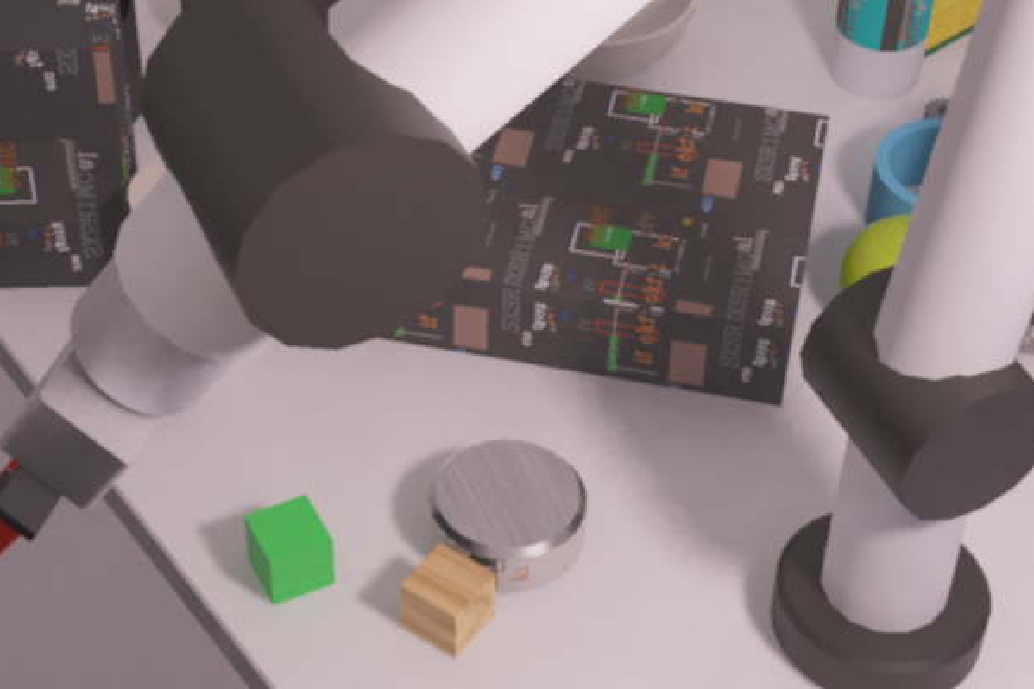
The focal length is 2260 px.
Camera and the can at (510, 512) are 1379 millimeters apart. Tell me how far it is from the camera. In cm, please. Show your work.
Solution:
Distance = 137.9 cm, as given
There's nothing to calculate: the depth is 137.9 cm.
